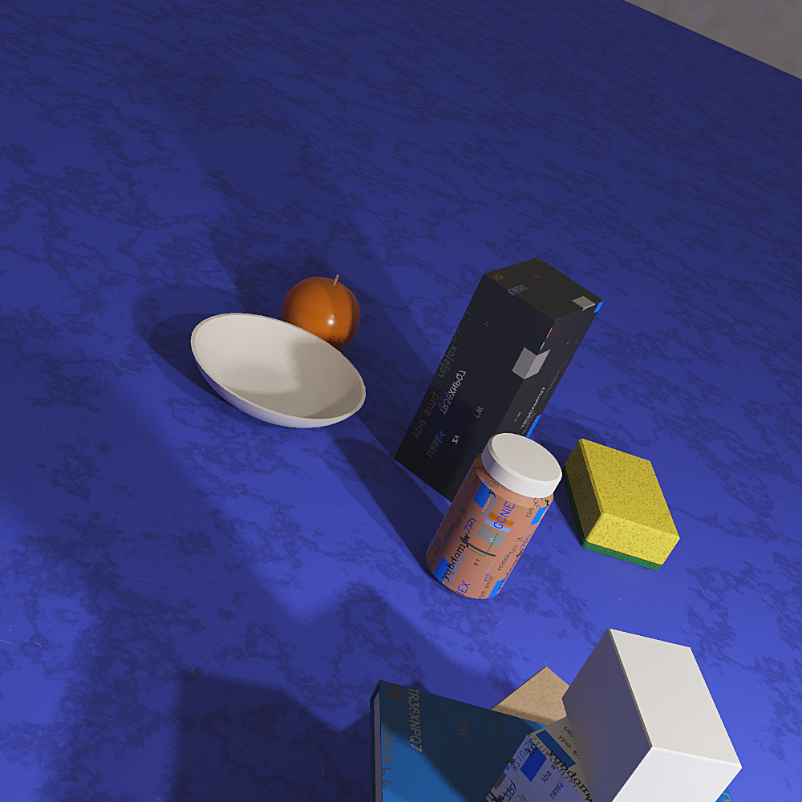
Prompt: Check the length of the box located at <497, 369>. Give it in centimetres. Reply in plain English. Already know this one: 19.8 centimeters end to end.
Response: 19.8cm.

